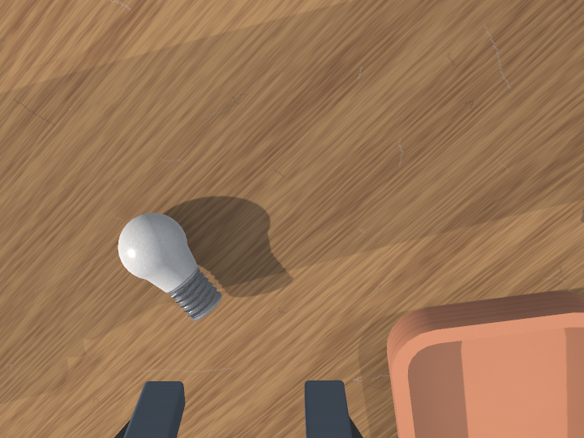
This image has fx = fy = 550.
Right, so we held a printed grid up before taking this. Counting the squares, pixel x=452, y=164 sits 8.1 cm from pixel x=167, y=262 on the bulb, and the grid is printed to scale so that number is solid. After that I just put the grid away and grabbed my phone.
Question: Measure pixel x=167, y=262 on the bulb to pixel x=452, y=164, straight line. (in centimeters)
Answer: 8.1 centimetres

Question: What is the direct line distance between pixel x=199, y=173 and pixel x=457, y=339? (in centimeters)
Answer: approx. 8.5 centimetres

